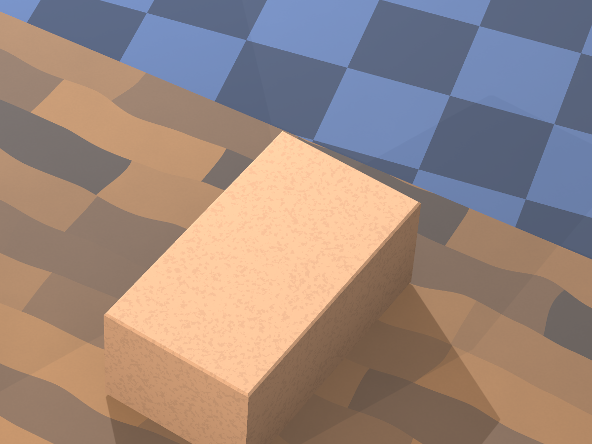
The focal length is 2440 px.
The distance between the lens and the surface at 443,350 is 0.87 metres.
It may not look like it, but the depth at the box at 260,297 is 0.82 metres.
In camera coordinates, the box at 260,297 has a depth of 0.82 metres.
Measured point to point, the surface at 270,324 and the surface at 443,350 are 0.08 metres apart.
